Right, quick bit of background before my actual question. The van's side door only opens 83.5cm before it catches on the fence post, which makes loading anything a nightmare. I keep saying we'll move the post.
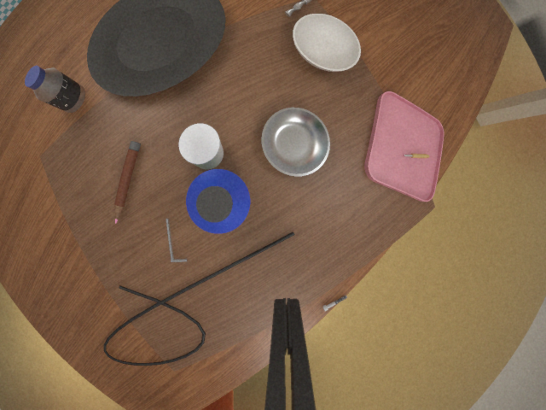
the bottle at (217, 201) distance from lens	19.5cm
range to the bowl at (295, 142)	32.8cm
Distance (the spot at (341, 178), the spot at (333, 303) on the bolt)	19.1cm
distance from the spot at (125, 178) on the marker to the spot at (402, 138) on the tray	42.2cm
